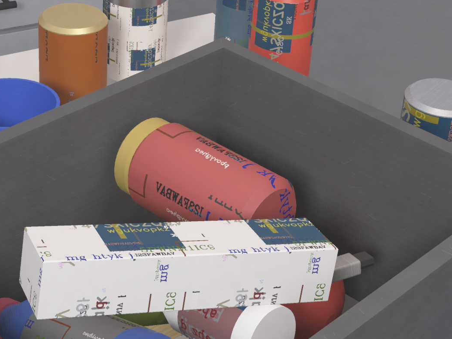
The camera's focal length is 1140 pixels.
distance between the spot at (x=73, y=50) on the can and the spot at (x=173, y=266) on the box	43 cm.
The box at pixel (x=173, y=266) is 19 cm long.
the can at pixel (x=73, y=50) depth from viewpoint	102.5 cm.
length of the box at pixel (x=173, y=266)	19 cm.
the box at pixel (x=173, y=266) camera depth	65.1 cm.
